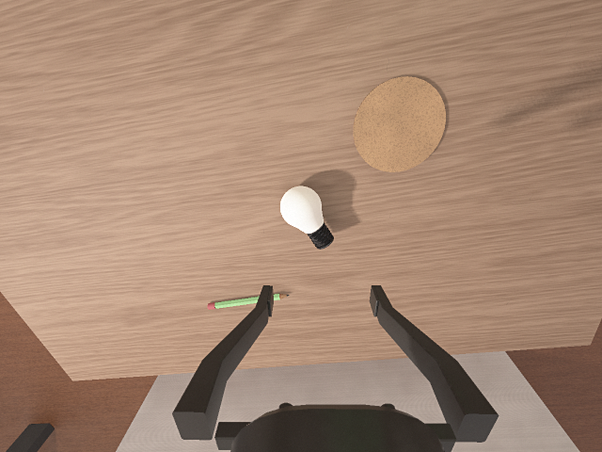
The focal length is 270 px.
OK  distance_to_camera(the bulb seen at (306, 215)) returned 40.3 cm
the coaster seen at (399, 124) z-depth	39.8 cm
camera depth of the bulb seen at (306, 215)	40.3 cm
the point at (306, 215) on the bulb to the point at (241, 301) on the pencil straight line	26.4 cm
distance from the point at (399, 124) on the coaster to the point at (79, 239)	61.2 cm
